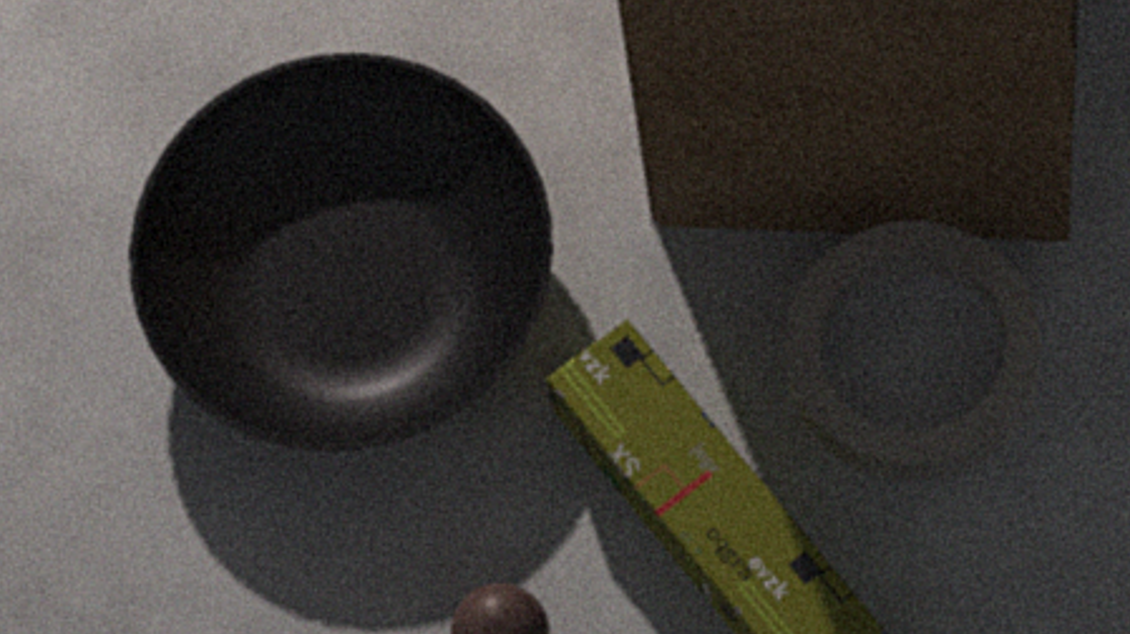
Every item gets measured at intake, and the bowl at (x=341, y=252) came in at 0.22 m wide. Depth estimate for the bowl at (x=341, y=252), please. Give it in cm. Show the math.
True size: about 22.0 cm (given)
Endpoints: (129, 252), (552, 252)
Size in pixels = 552 - 129 = 423 px
Focal length: about 6640 px
Depth = focal length * true size / size in pixels = 6640 * 22.0 / 423 = 345.3 cm
